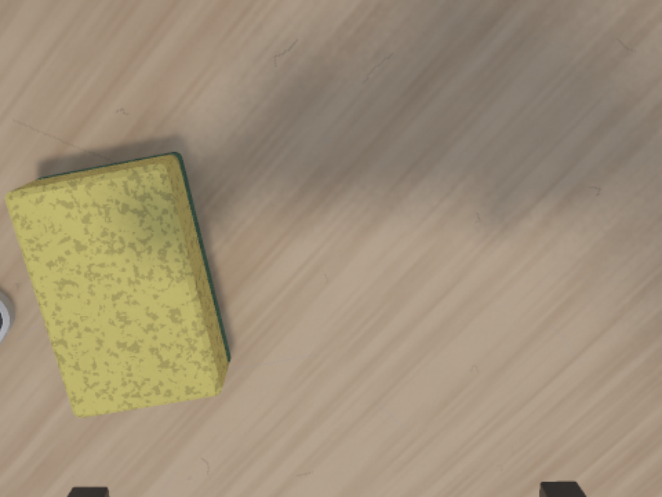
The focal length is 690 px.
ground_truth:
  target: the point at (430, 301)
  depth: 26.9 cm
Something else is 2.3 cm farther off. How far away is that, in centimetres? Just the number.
29.2
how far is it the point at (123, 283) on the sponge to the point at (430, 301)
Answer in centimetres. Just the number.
11.6
